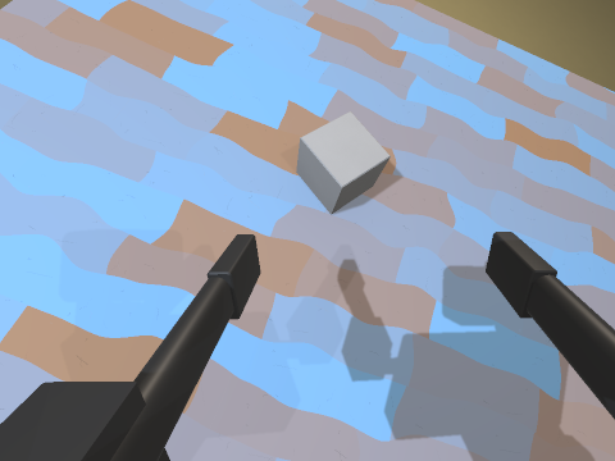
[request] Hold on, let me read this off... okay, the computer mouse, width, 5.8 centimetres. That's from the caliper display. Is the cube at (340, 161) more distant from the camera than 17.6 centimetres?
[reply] Yep.
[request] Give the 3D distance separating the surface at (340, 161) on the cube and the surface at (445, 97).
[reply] About 19.2 centimetres.
